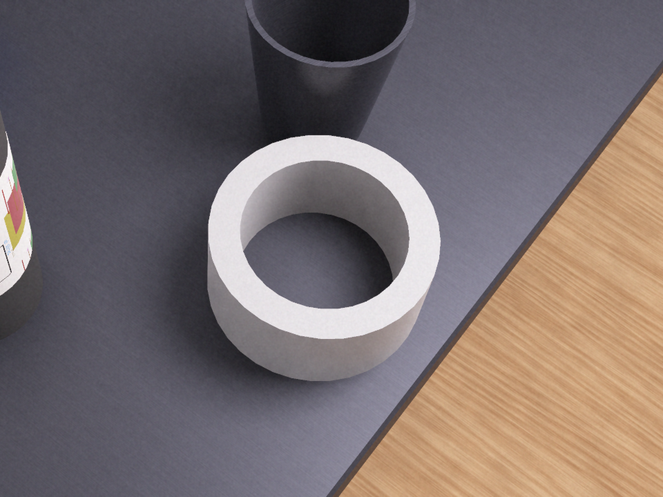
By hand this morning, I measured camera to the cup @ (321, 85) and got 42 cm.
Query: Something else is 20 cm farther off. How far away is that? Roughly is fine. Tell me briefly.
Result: That would be 62 cm.
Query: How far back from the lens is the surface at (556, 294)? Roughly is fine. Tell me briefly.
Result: It's 111 cm away.
